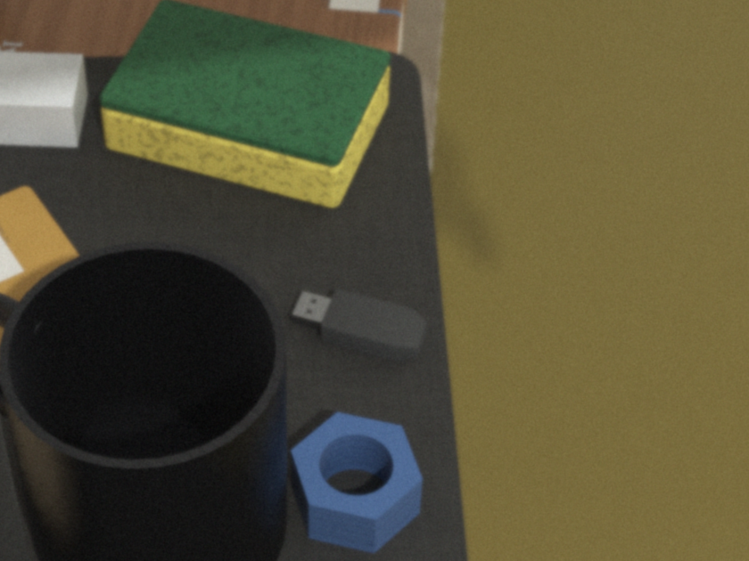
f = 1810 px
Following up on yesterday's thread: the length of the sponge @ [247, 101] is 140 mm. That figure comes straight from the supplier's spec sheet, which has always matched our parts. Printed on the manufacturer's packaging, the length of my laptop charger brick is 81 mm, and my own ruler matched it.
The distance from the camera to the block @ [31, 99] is 966 mm.
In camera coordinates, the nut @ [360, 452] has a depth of 827 mm.
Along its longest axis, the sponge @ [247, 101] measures 140 mm.
